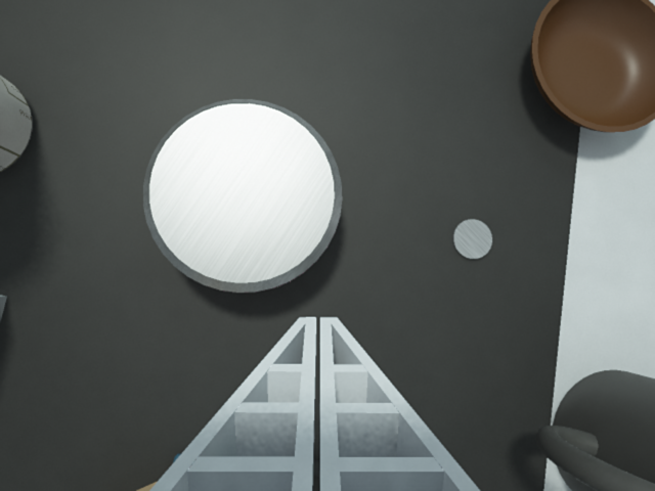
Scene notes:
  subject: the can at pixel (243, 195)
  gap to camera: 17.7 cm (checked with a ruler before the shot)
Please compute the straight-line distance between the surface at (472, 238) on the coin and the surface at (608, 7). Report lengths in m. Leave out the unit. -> 0.147
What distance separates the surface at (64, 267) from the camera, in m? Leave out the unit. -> 0.201
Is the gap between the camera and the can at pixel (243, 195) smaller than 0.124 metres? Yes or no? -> No
